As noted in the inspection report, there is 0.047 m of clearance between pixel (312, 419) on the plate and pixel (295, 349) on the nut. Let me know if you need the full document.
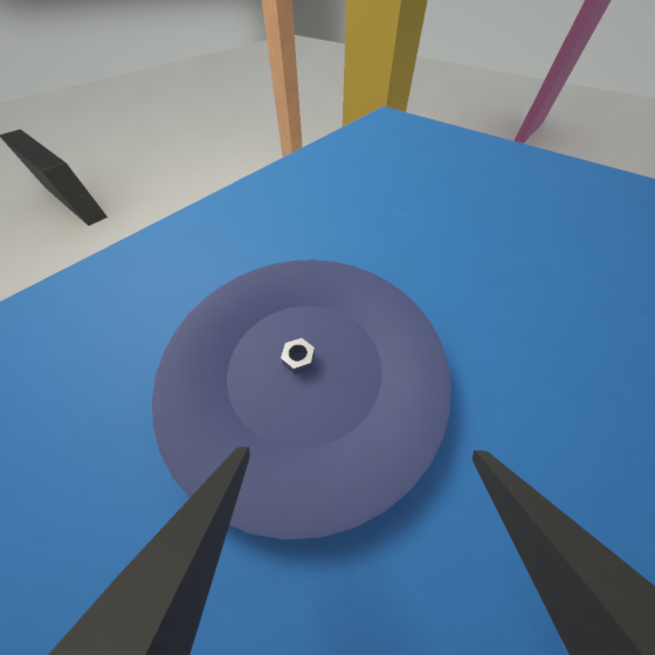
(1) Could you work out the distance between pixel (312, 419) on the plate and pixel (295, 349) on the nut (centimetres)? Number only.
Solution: 4.7
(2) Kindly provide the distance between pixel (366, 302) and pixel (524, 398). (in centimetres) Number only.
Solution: 11.9
